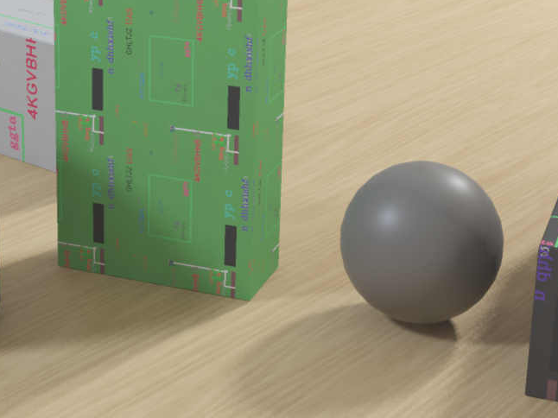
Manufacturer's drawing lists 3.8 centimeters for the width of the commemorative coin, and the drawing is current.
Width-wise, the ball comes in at 6.5 centimeters.
